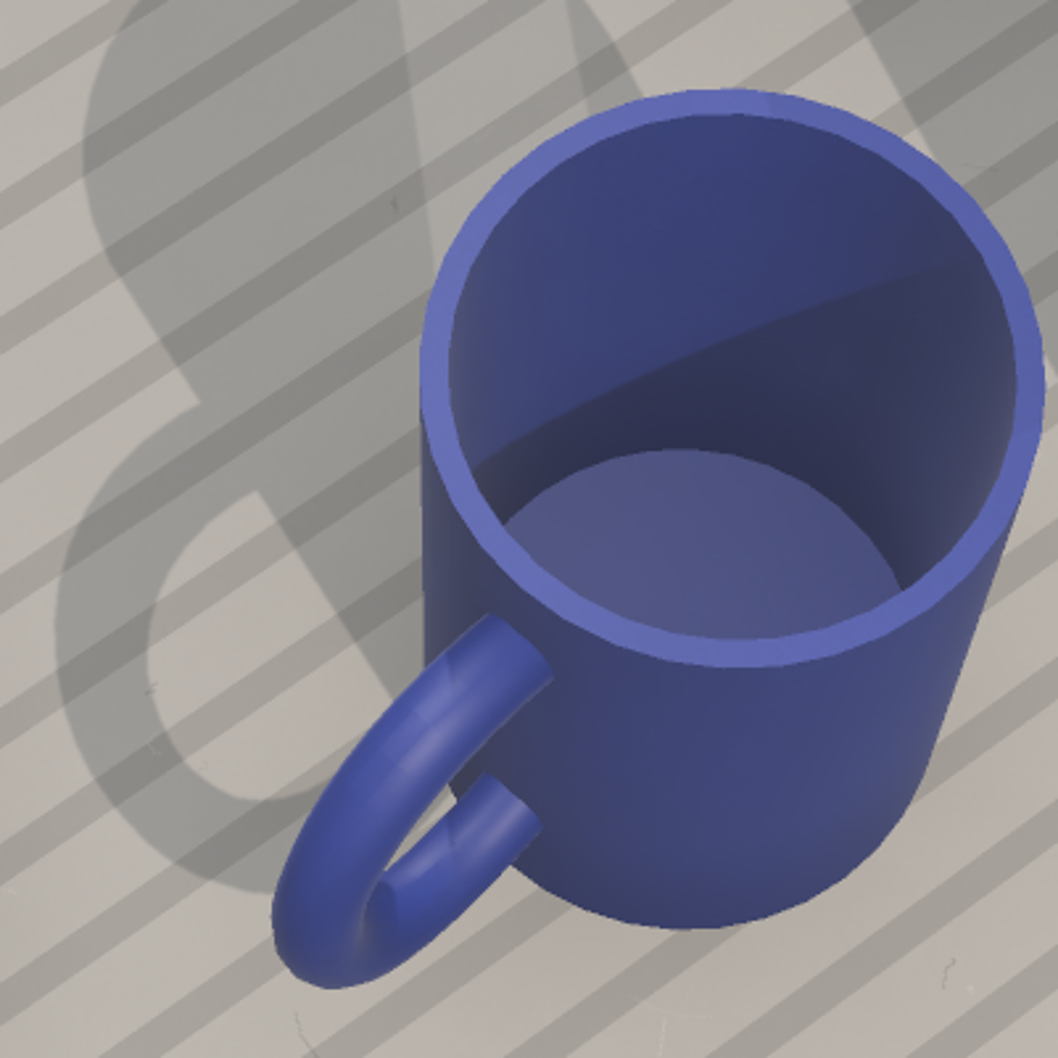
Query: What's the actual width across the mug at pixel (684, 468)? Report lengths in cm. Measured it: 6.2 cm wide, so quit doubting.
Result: 6.2 cm
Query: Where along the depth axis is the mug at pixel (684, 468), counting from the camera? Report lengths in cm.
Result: ~54 cm
